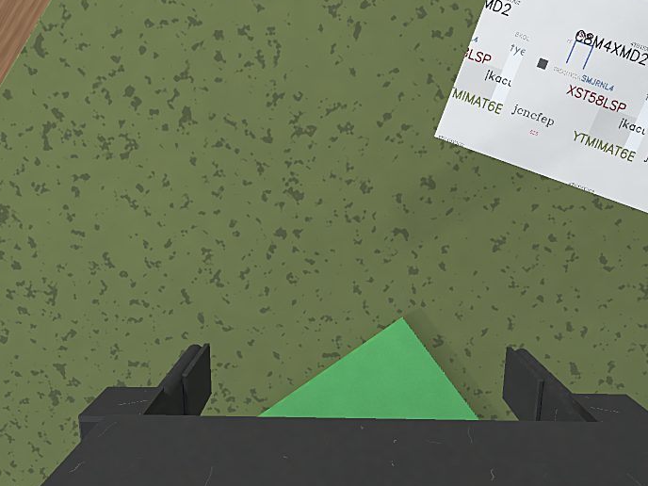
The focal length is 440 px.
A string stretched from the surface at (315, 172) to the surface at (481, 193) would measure 0.072 meters.
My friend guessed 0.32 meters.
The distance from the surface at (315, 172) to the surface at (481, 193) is 0.072 meters.
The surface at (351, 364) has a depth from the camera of 0.202 meters.
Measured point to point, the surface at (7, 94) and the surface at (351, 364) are 0.192 meters apart.
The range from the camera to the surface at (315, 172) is 0.193 meters.
